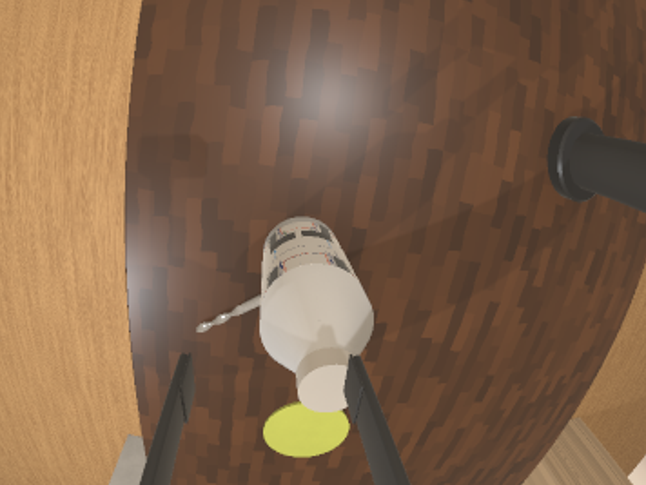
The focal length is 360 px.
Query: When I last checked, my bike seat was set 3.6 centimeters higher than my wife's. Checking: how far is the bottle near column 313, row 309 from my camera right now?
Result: about 17.9 centimeters
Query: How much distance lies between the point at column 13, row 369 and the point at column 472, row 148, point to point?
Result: about 179.1 centimeters
